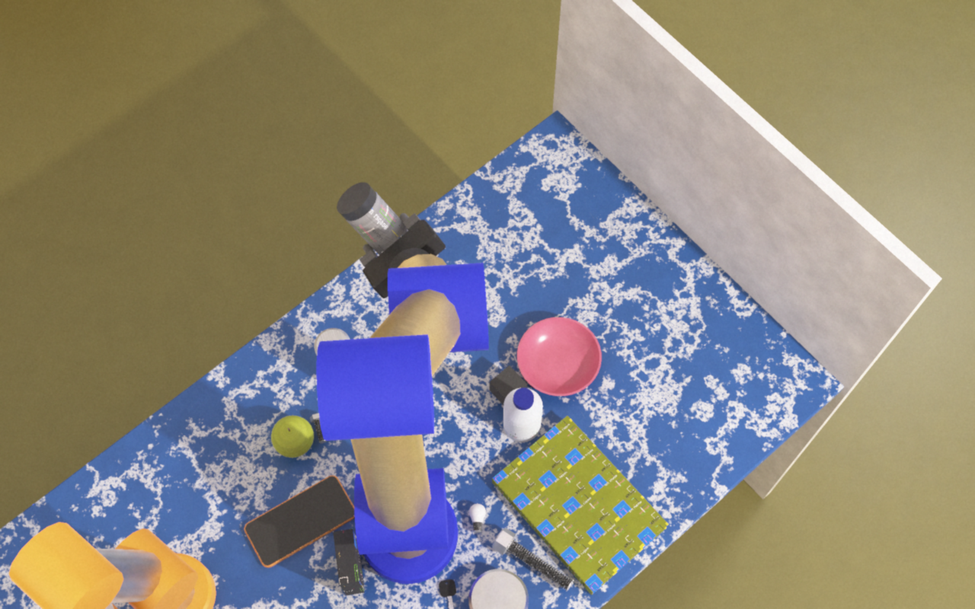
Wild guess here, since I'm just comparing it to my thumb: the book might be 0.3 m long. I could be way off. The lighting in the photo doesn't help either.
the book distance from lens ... 1.79 m
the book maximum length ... 0.22 m
